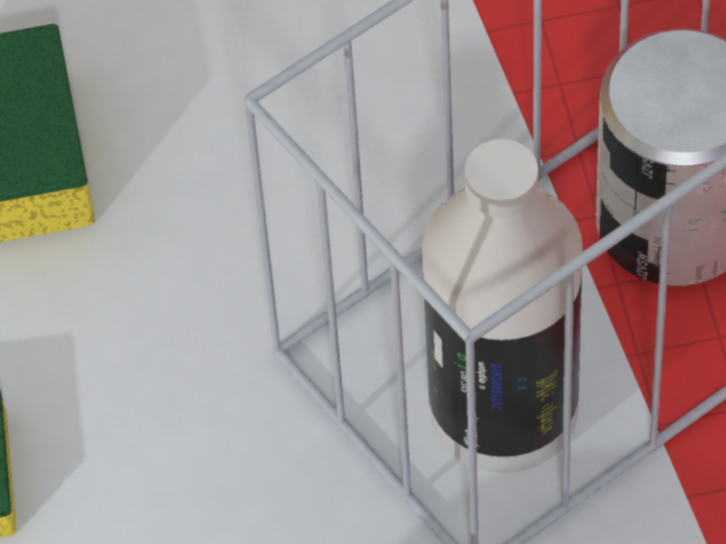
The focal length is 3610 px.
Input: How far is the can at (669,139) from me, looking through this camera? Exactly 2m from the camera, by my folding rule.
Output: 2m
